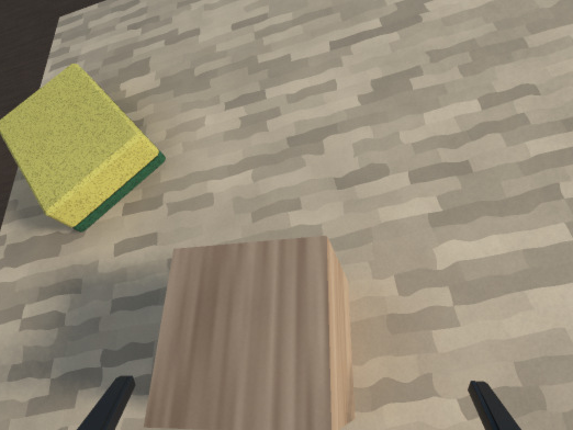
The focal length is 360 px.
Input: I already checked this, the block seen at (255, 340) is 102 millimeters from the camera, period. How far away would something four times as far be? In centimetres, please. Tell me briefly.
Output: That would be 40.8 centimetres.
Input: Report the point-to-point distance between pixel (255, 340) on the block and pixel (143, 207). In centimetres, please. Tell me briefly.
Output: The Euclidean distance from pixel (255, 340) on the block to pixel (143, 207) measures 13.2 centimetres.
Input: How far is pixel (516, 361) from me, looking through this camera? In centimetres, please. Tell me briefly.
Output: Pixel (516, 361) has a depth from the camera of 12.5 centimetres.
